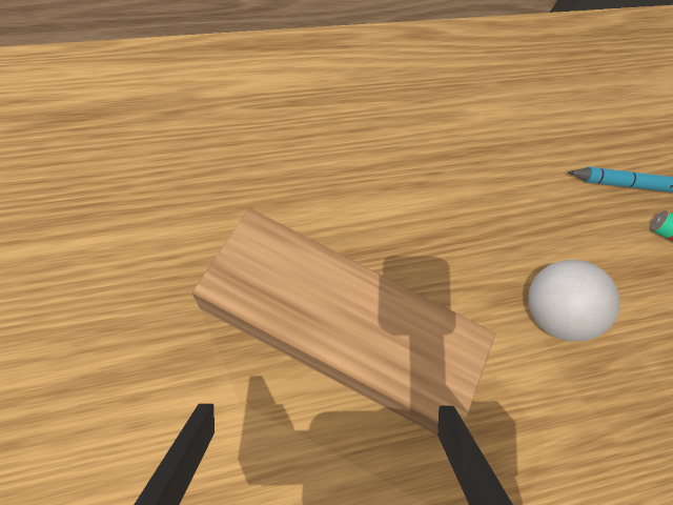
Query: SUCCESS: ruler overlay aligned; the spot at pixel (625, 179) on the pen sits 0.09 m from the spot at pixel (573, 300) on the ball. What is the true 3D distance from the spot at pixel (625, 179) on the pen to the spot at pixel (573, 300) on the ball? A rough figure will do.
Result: 0.09 m
